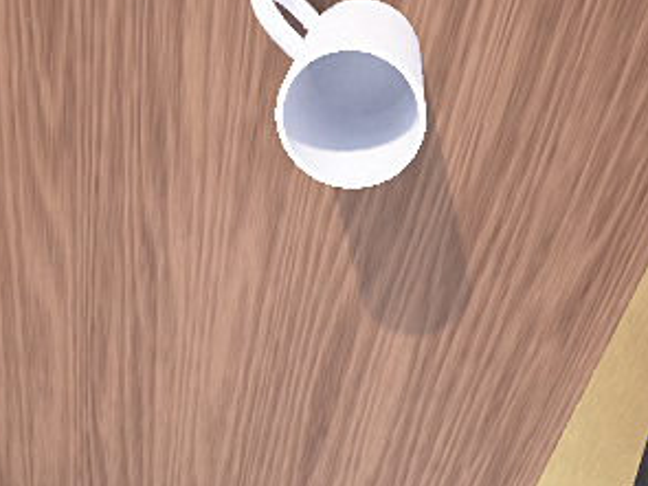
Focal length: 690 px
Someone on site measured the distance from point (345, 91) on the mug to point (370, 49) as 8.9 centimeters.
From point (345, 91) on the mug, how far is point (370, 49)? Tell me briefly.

8.9 centimeters

